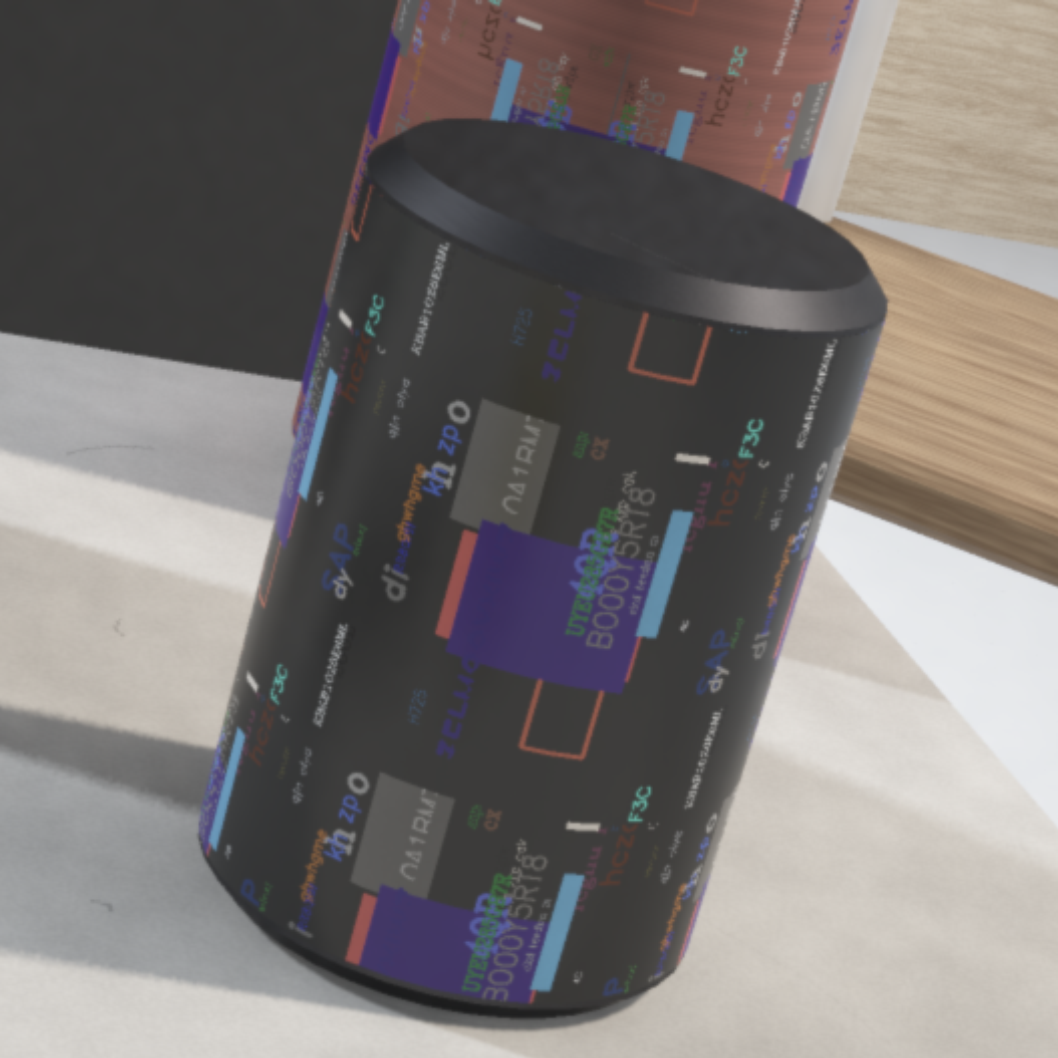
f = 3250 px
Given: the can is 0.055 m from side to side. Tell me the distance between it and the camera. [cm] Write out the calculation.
Actual size = 5.5 cm (your figure)
Opposite edges: (277, 508), (781, 643)
Apparent size = √((781 - 277)² + (643 - 508)²) = 522 px
Distance from the camera = focal length · actual size / apparent size = 3250 · 5.5 / 522 = 34.2 cm
